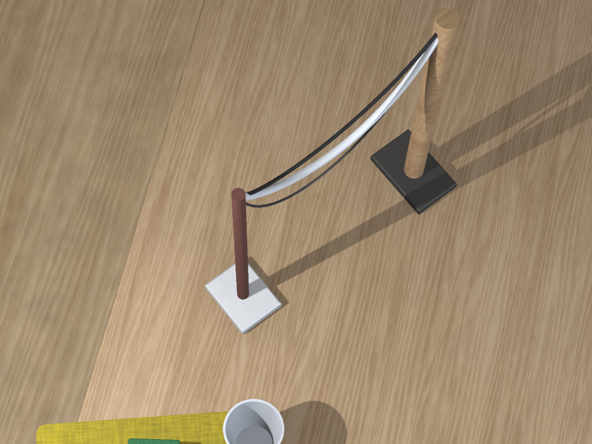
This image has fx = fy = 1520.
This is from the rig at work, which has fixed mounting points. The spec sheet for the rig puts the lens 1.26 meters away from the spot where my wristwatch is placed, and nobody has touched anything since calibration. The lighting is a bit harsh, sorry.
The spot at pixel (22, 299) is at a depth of 2.86 meters.
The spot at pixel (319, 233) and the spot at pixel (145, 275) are 0.24 meters apart.
